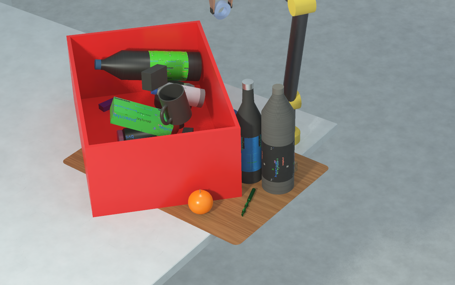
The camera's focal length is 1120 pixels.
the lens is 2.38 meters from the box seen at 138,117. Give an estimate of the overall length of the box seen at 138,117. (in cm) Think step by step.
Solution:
Depth ≈ 238.0 cm (your figure)
Opposite edges: (110, 109), (173, 126)
Apparent size = √((173 − 110)² + (126 − 109)²) = 65 px
Actual size = depth × apparent size ÷ focal length = 238.0 × 65 ÷ 1120 = 13.8 cm
